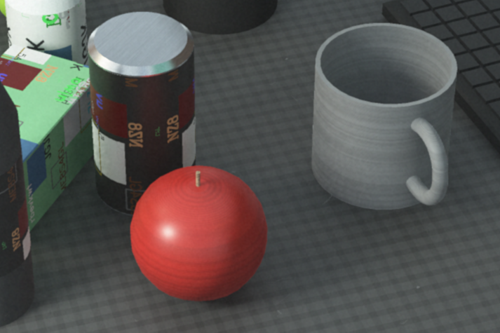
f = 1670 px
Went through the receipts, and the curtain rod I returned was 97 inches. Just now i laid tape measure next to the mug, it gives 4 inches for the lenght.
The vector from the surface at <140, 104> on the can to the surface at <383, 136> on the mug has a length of 5 inches.
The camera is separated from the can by 33 inches.
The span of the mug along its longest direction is 4 inches.
